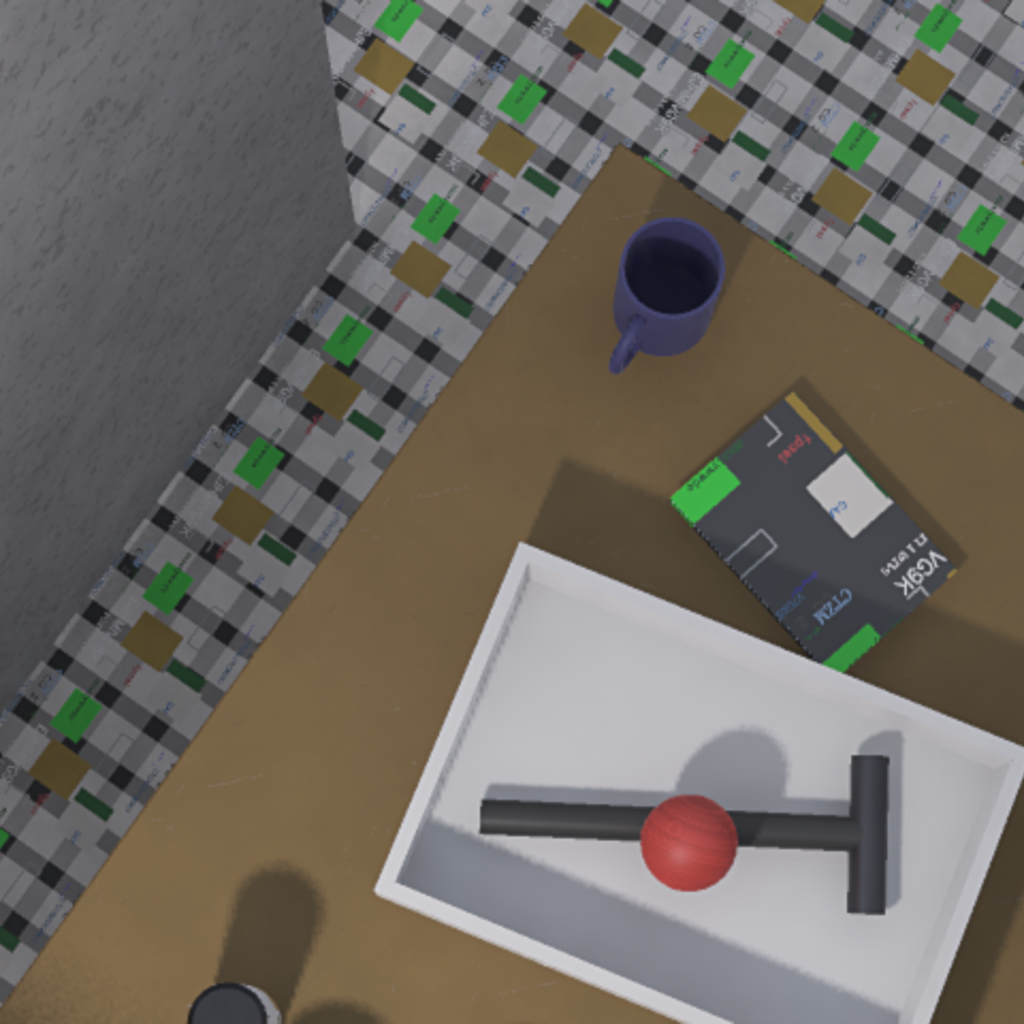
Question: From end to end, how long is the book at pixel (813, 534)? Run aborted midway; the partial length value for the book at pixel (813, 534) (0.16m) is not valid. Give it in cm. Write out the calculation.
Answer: Depth ≈ 207.5 cm
Edge pixels: (733, 447), (894, 625)
Apparent size = √((894 − 733)² + (625 − 447)²) = 240 px
Focal length ≈ 2900 px
True size = depth × apparent size ÷ focal length = 207.5 × 240 ÷ 2900 = 17.2 cm
